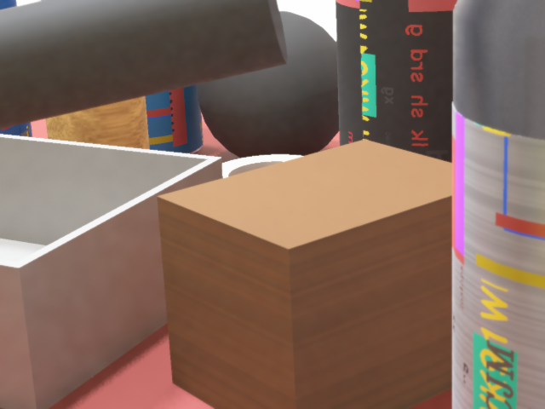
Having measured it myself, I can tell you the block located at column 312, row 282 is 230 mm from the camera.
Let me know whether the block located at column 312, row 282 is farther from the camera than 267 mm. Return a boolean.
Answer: False
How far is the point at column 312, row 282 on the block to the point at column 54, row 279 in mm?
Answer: 63 mm
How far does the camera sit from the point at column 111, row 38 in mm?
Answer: 178 mm
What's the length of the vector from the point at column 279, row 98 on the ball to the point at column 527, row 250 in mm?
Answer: 243 mm
